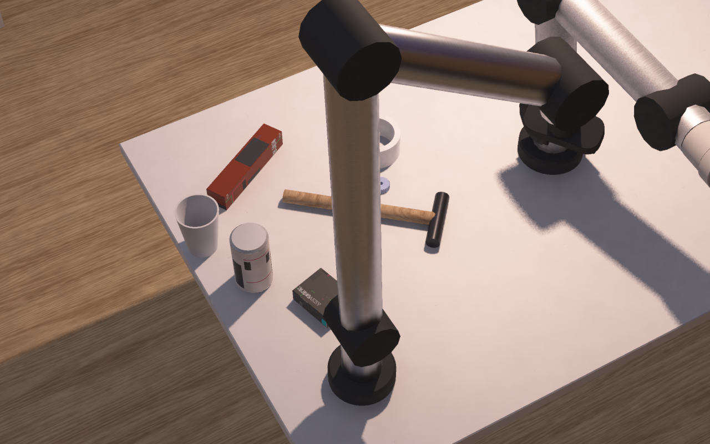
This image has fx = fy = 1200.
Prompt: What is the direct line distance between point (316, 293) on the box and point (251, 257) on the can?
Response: 0.13 m.

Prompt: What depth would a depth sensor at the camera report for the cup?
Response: 2.15 m.

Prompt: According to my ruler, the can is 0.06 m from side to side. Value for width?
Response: 0.06 m.

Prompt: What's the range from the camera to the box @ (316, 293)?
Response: 1.93 m.

